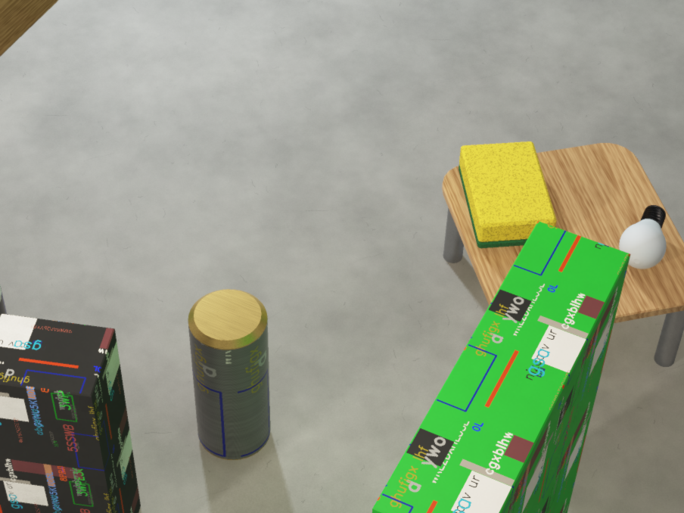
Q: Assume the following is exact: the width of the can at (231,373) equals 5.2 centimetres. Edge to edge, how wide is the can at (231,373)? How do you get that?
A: Real size ≈ 5.2 cm, as given
Answer: 5.2 cm
